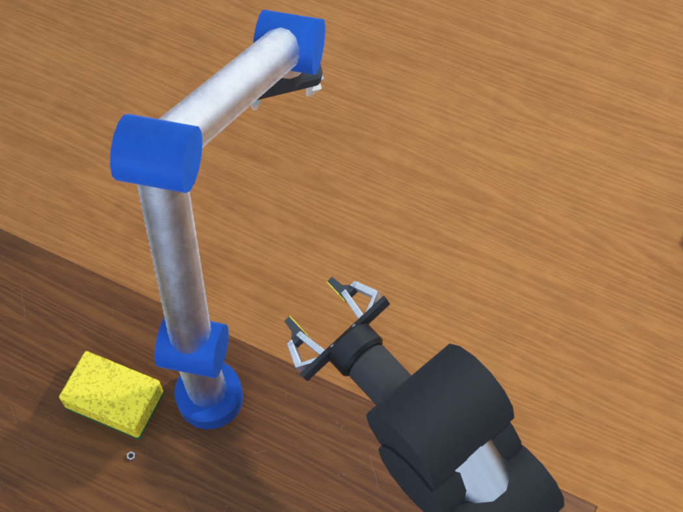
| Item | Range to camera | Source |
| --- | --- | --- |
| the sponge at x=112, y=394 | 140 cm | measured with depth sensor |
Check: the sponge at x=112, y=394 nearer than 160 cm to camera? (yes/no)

Yes

